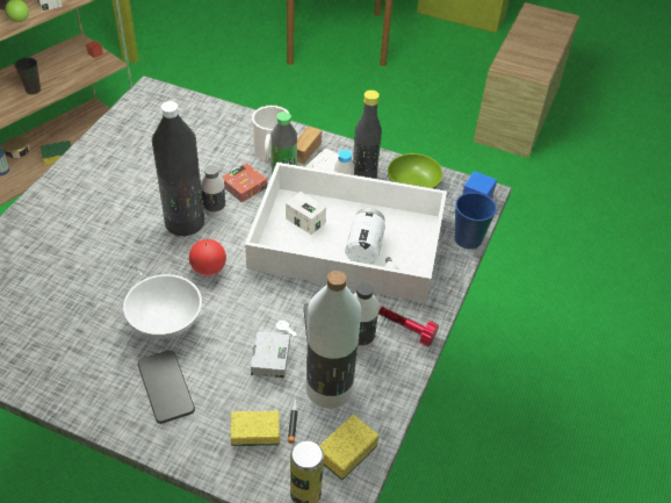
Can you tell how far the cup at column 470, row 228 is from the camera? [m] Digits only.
1.72
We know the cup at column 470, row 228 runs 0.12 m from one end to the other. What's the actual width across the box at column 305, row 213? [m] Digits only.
0.09
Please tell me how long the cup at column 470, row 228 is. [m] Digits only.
0.12
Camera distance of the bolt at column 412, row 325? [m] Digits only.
1.64
